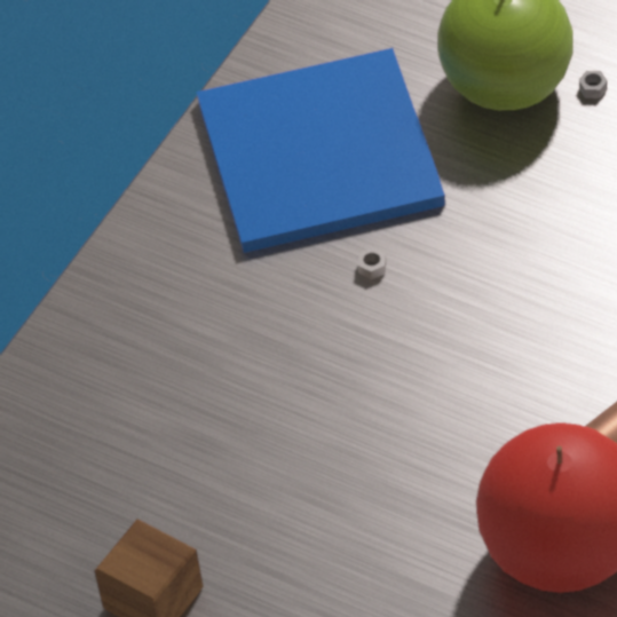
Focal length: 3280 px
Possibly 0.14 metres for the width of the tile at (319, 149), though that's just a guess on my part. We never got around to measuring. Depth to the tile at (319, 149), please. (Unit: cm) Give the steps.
Real span ≈ 10.2 cm
Edge pixels: (219, 172), (420, 125)
Span in pixels = sqrt((420 - 219)^2 + (172 - 125)^2) = 206 px
Depth = focal length * real span / span in pixels = 3280 * 10.2 / 206 = 162.4 cm
